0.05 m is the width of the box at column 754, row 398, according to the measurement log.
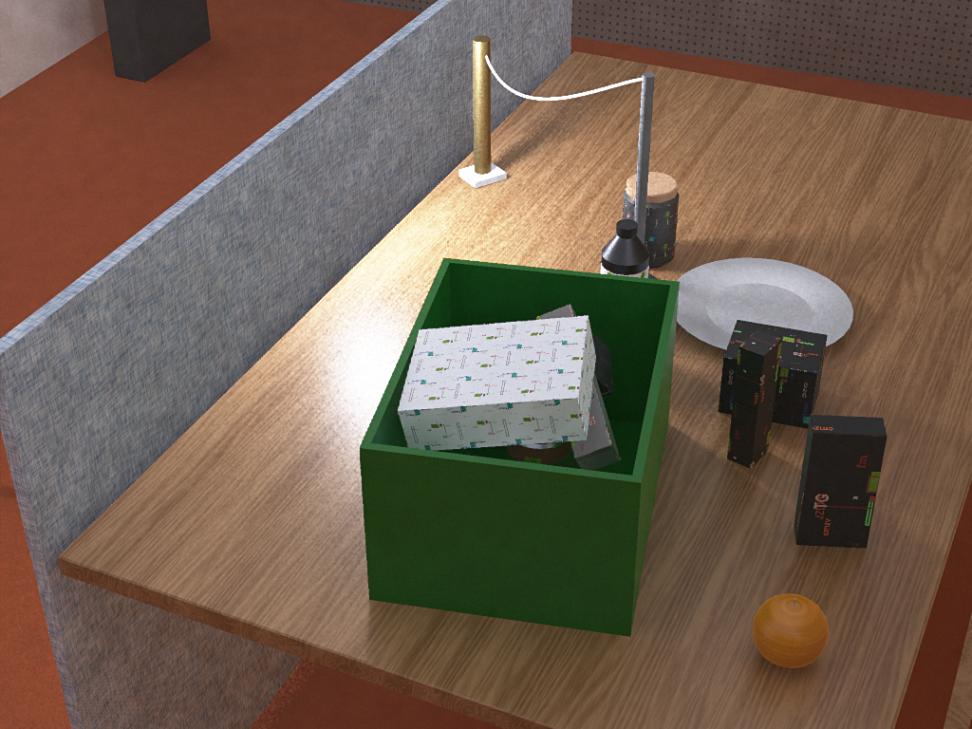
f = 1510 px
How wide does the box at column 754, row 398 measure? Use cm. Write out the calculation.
Real size ≈ 5.0 cm (given)
So the width is 5.0 cm.
